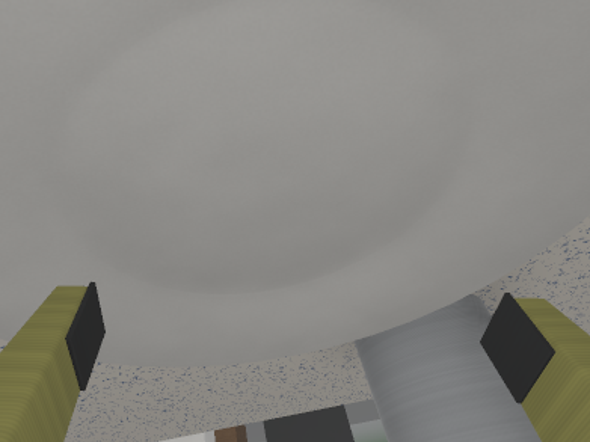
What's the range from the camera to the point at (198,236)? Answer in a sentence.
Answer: It's roughly 13.1 cm from the lens.
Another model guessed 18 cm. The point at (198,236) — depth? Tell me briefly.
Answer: Looks like 13.1 cm.
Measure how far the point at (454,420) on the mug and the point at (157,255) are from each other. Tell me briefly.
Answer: 14.4 cm or so.
